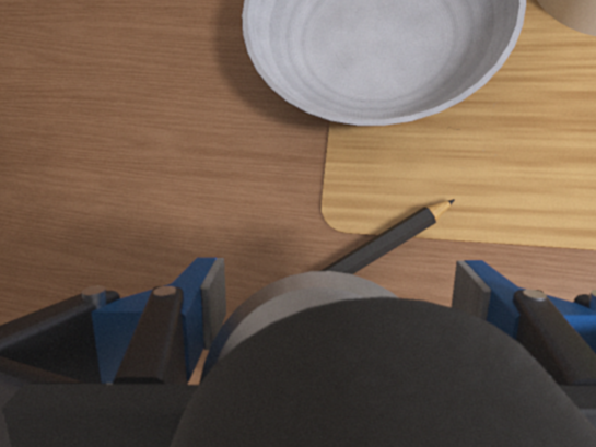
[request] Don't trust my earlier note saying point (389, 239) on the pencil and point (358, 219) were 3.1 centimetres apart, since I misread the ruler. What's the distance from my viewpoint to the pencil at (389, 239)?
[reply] 21 centimetres
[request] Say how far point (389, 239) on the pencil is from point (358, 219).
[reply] 2.4 centimetres
